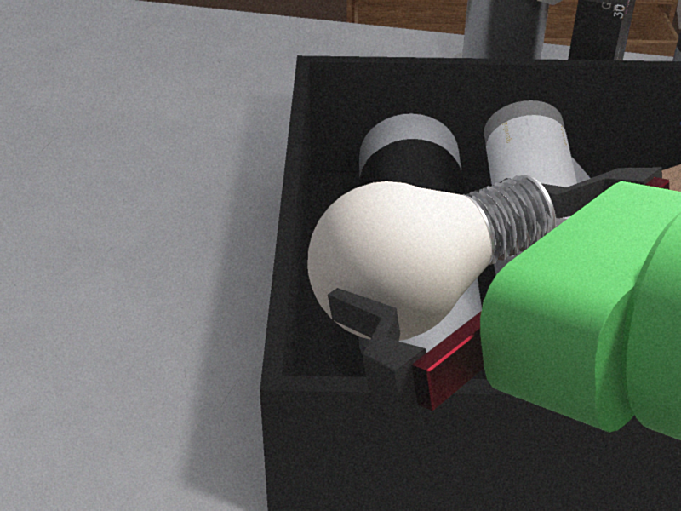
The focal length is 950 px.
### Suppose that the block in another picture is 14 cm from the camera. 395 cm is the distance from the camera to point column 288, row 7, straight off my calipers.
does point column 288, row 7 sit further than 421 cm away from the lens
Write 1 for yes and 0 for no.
0

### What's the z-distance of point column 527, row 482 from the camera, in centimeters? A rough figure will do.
That's 77 cm.

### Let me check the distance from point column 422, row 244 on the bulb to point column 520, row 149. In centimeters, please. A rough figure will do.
Straight line: 55 cm.

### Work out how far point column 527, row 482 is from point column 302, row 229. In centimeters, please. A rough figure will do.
37 cm

